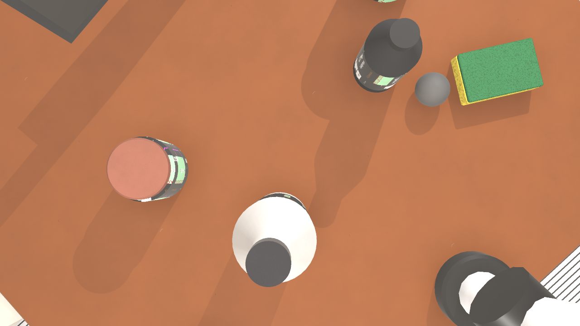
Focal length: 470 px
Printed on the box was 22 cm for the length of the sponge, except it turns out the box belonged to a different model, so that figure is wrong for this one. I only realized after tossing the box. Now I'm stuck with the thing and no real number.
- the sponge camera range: 58 cm
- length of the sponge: 10 cm
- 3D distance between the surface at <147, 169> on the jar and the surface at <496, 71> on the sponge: 44 cm
